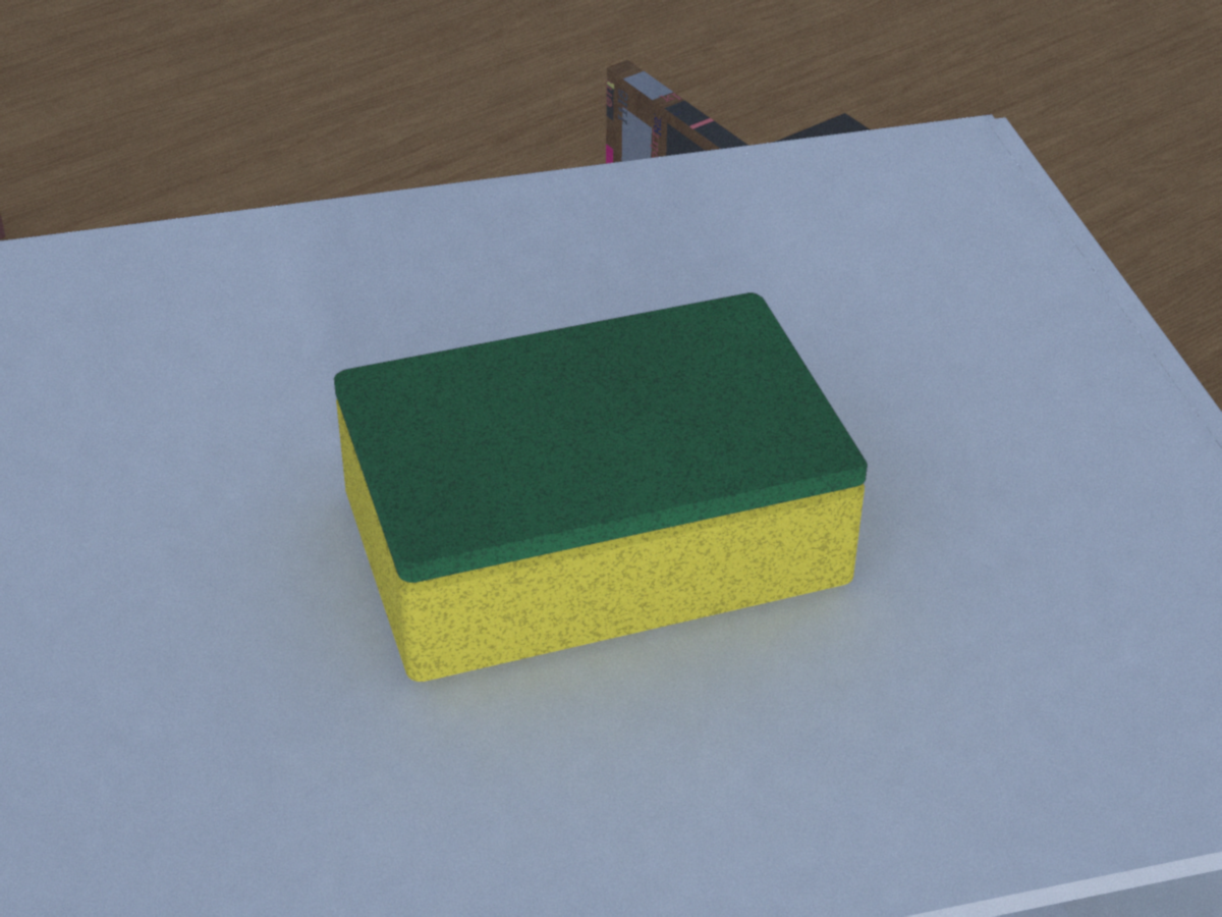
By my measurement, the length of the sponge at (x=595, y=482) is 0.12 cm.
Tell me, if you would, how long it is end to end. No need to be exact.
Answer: 0.12 cm can't be right. It looks like about 0.12 m.
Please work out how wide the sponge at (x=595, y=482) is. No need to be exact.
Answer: ~0.08 m.
